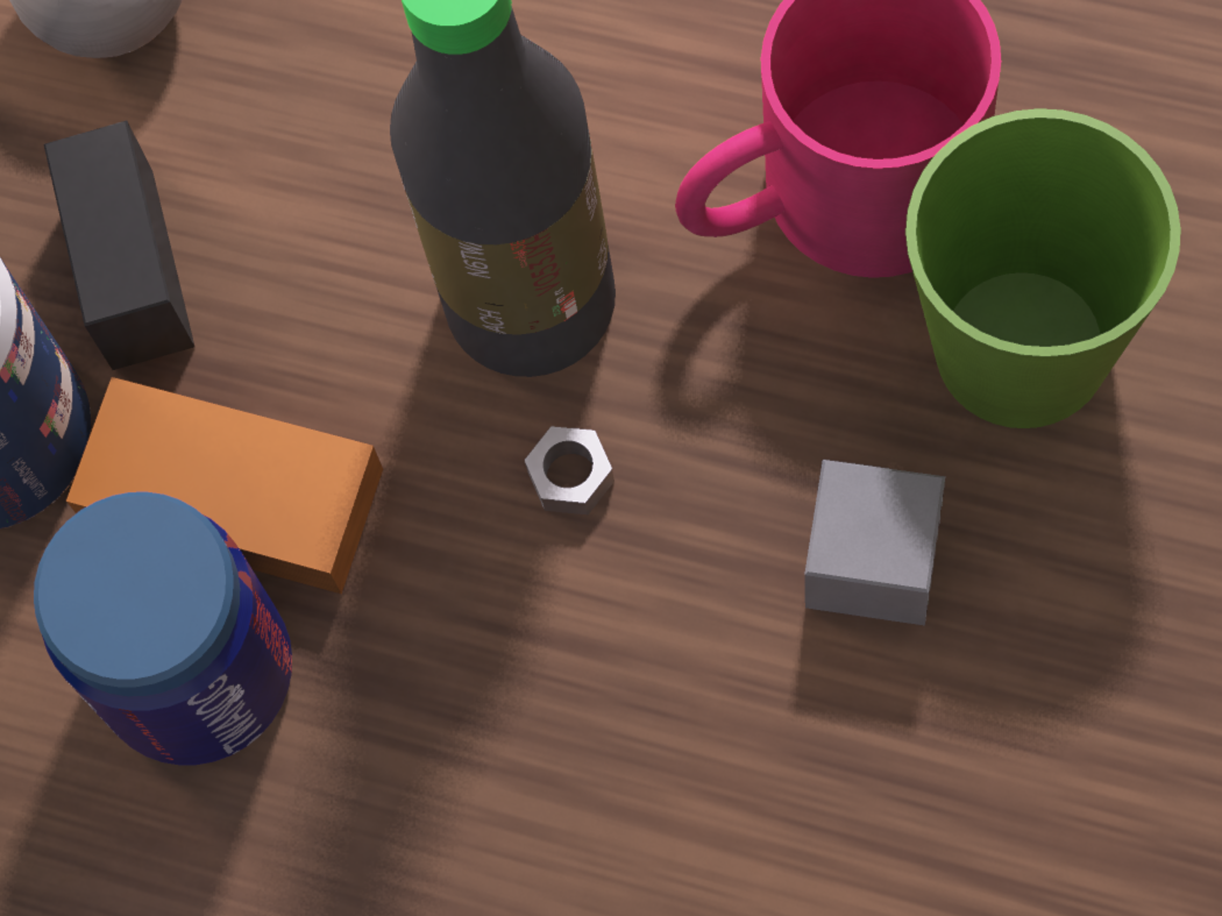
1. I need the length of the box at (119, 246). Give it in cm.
8.1
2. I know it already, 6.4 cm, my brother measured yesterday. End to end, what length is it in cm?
6.4
